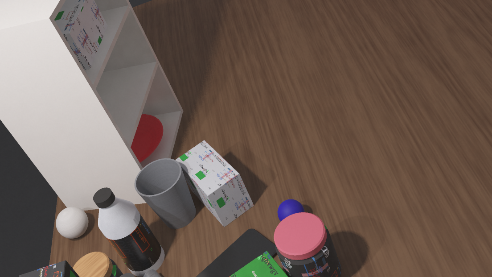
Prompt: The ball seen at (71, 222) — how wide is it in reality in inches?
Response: 2.2 inches

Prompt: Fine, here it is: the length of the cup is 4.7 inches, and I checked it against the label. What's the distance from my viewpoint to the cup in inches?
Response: 39.3 inches

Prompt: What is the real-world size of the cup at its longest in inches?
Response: 4.7 inches

